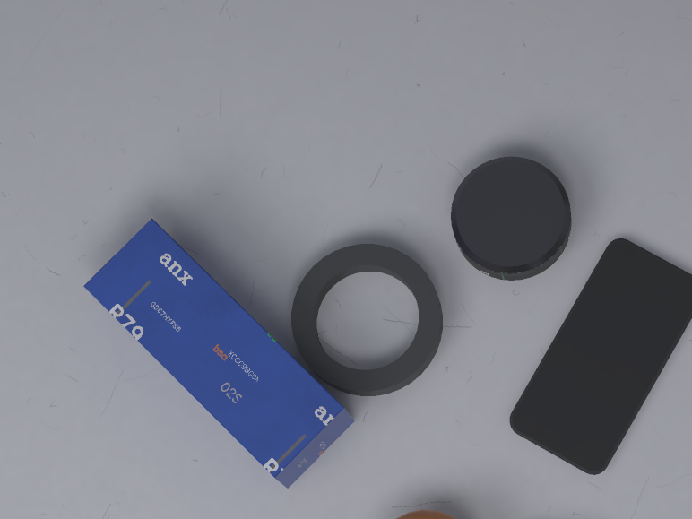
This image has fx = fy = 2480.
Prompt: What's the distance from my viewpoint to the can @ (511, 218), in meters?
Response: 1.76m

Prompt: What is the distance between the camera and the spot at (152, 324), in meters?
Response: 1.74m

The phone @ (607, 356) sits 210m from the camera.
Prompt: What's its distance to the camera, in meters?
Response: It looks closer to 1.76m, so I'd double-check that 210m.

